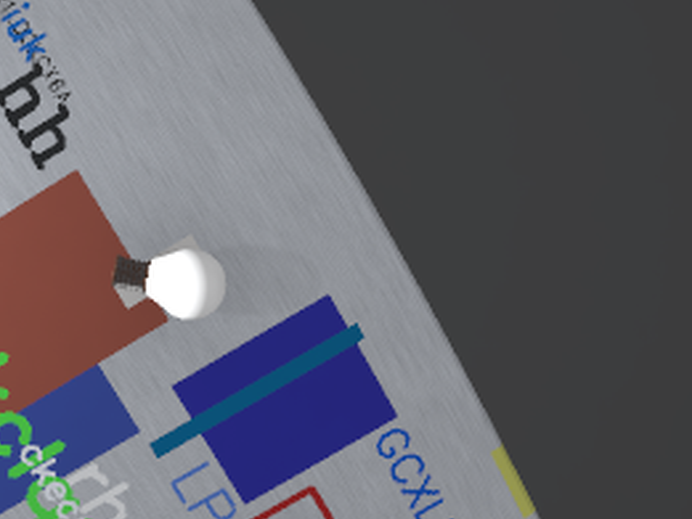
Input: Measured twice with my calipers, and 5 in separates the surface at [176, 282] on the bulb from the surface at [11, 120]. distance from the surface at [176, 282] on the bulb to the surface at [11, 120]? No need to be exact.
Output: 5 in.
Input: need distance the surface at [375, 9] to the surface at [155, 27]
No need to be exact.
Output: 50 in.
